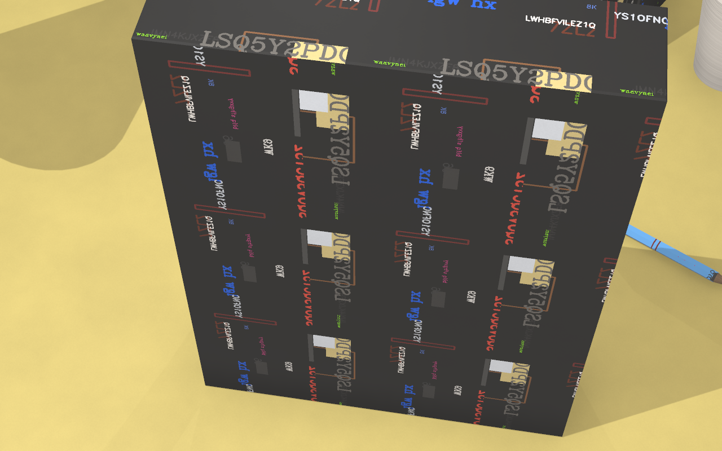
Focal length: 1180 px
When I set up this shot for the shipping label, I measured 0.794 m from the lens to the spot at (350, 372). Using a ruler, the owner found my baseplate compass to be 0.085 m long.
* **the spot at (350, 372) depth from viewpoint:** 0.794 m
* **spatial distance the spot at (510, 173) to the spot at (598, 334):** 0.306 m
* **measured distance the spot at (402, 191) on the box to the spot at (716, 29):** 0.452 m
